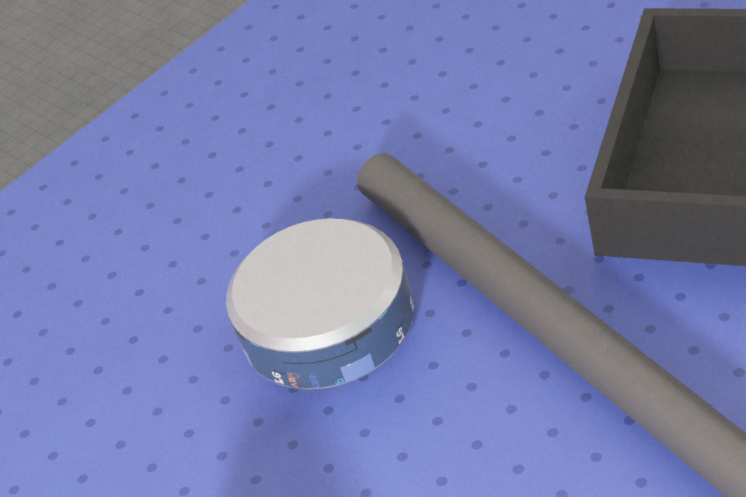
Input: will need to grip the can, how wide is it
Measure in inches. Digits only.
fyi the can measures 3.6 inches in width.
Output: 3.6
